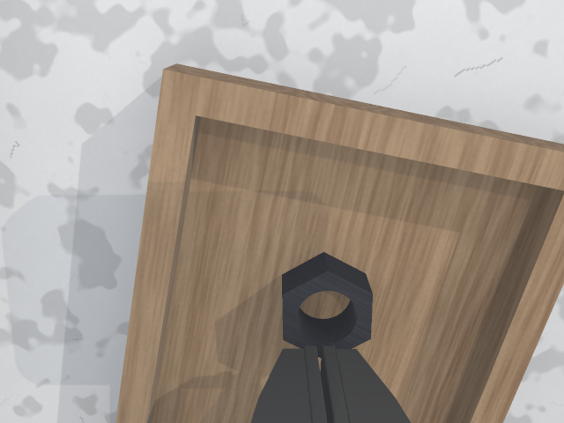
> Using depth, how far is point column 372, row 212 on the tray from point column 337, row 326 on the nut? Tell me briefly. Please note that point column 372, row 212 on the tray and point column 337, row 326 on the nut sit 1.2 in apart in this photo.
1.2 in, as you mentioned.
